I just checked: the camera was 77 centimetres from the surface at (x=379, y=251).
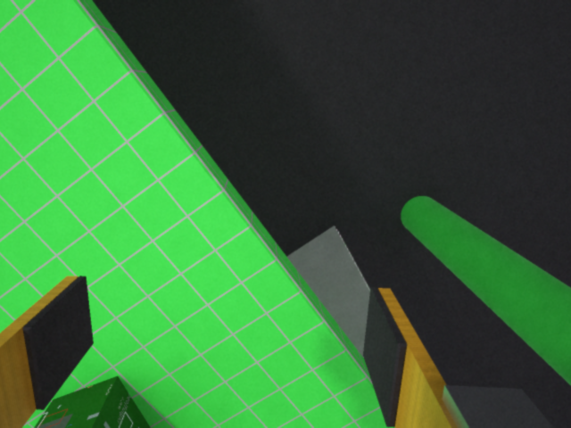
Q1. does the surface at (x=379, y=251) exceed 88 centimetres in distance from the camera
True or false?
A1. False.

